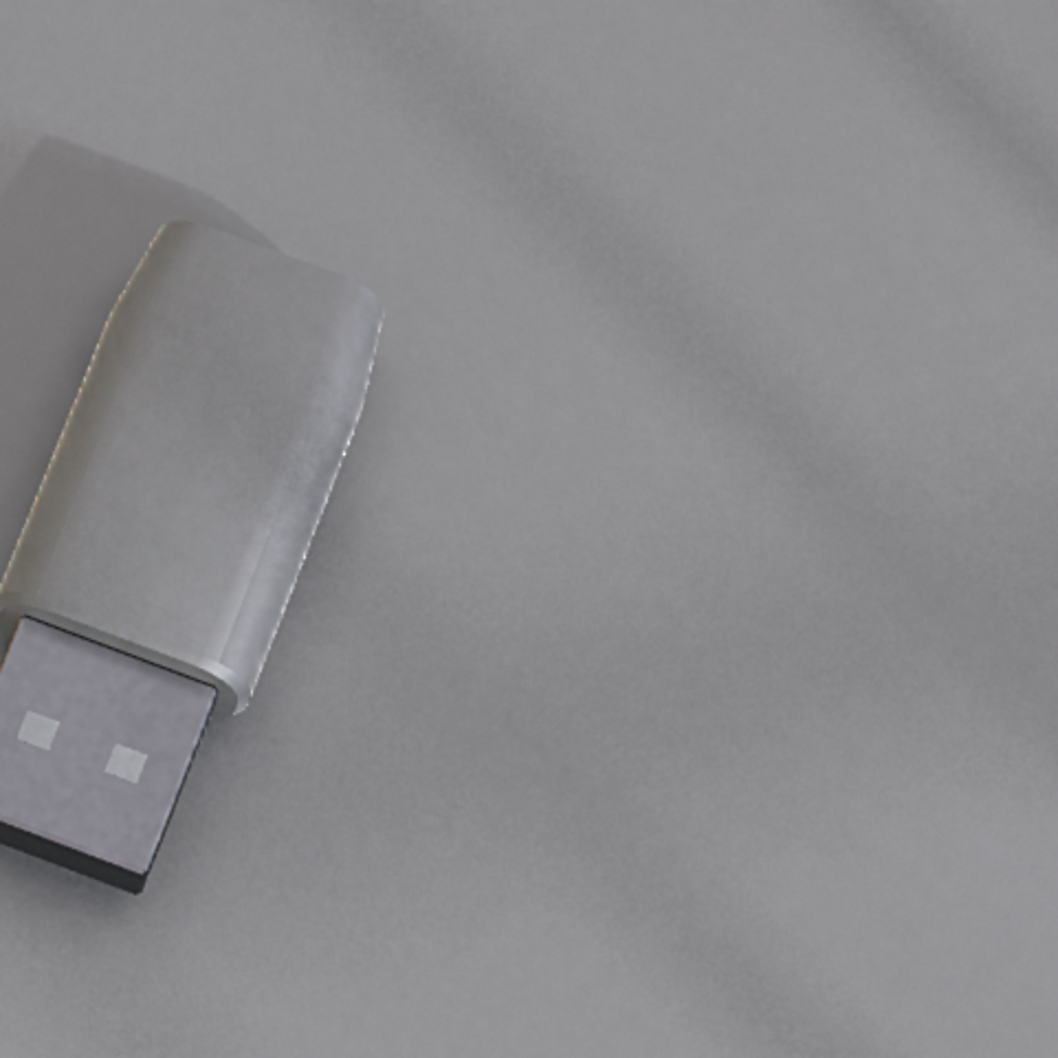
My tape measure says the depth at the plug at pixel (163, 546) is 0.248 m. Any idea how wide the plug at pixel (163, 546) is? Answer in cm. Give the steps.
Depth = 24.8 cm, as given
Endpoints: (33, 506), (286, 604)
Size in pixels = √((286 - 33)² + (604 - 506)²) = 271 px
Focal length ≈ 6090 px
Real size = depth · size in pixels / focal length = 24.8 · 271 / 6090 = 1.1 cm
